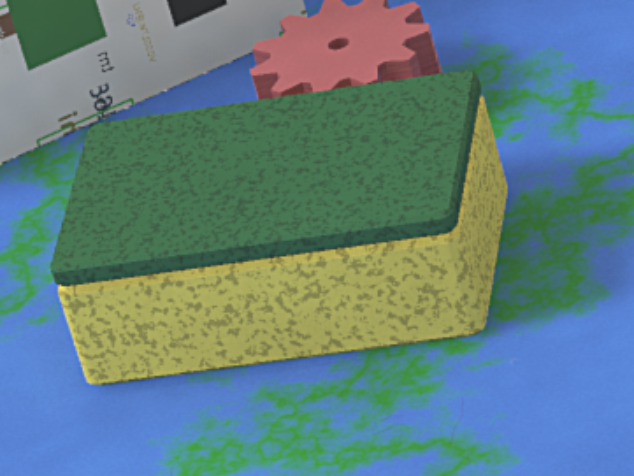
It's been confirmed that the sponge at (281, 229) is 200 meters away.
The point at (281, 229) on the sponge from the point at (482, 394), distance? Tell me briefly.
That's roughly 0.06 meters.

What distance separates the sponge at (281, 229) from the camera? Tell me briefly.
200 meters can't be right. It looks like about 1.37 meters.

